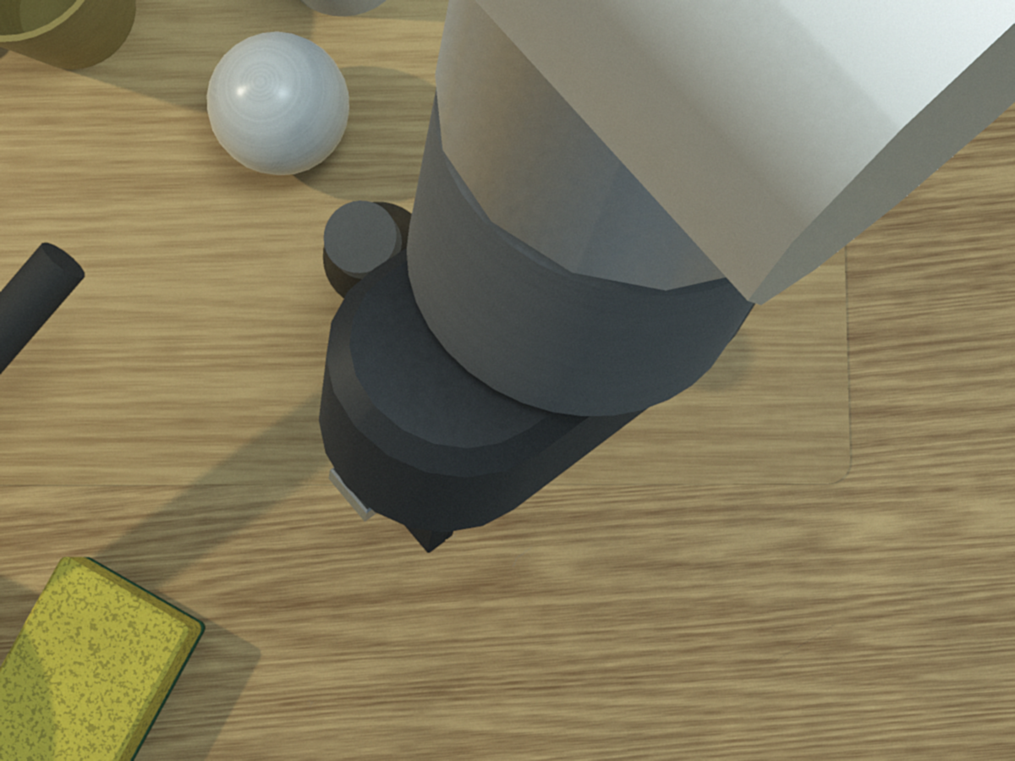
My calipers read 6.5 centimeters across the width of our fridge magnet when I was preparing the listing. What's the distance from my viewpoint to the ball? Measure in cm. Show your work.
Actual span: about 6.5 cm
Endpoints: (228, 53), (329, 154)
Apparent span = sqrt((329 - 228)^2 + (154 - 53)^2) = 143 px
Focal length: about 1440 px
Depth = focal length * actual span / apparent span = 1440 * 6.5 / 143 = 65.5 cm
